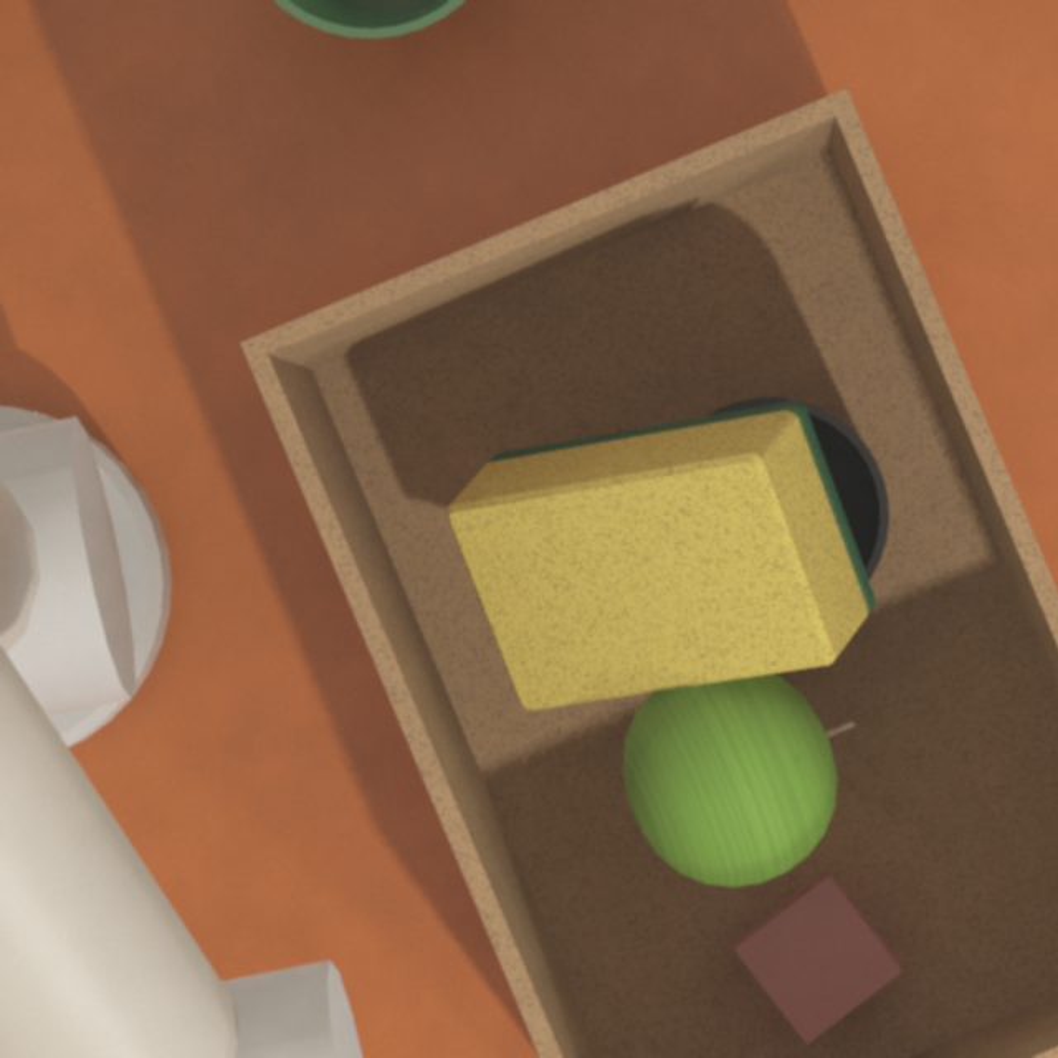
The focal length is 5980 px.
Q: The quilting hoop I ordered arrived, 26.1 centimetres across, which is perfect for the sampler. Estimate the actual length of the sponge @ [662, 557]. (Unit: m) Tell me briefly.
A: Along its longest axis, the sponge @ [662, 557] measures 0.12 metres.
